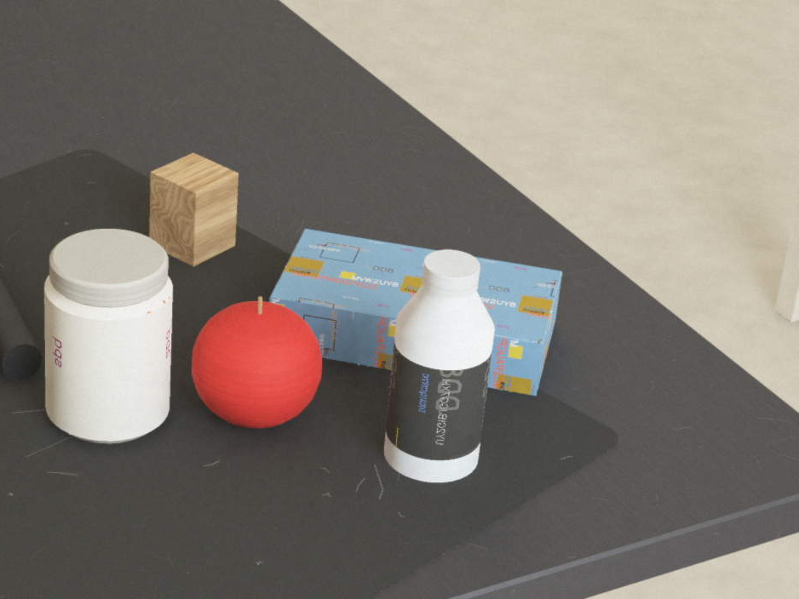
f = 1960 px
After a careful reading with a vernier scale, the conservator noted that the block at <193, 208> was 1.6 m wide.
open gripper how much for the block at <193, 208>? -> About 0.057 m, going by the photo. Is 1.6 m a typo?
